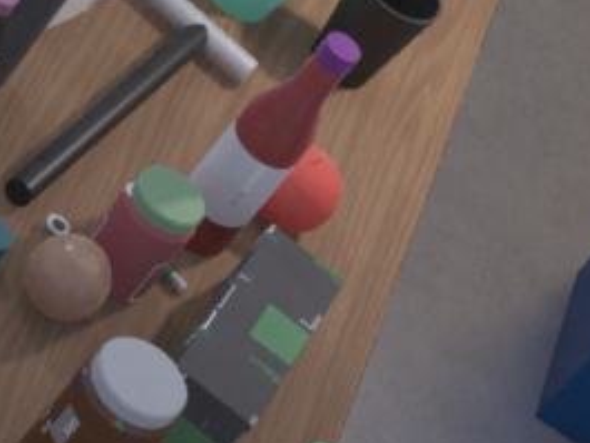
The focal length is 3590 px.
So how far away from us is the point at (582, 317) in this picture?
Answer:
4.39 m
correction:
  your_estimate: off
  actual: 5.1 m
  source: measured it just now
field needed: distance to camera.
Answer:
5.1 m
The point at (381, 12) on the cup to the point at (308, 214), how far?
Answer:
0.27 m
